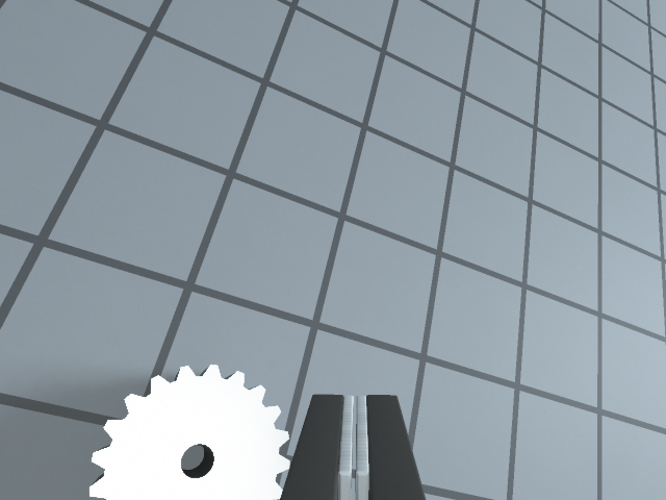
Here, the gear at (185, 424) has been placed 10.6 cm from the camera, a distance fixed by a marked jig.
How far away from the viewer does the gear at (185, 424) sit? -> 10.6 cm
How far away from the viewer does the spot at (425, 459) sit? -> 14.3 cm
